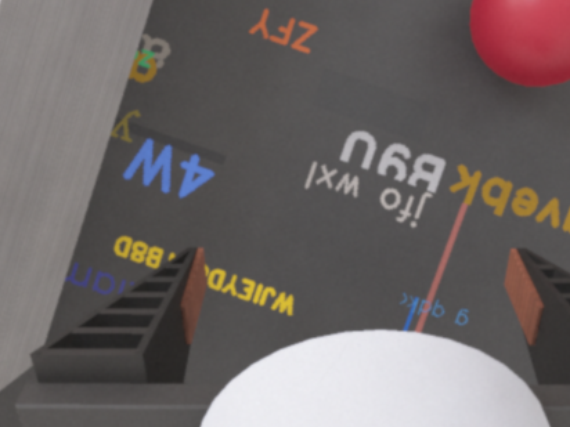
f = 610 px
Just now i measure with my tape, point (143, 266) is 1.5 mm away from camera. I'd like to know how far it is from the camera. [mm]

It looks closer to 221 mm, so I'd double-check that 1.5 mm.

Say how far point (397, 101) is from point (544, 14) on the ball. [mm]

About 59 mm.

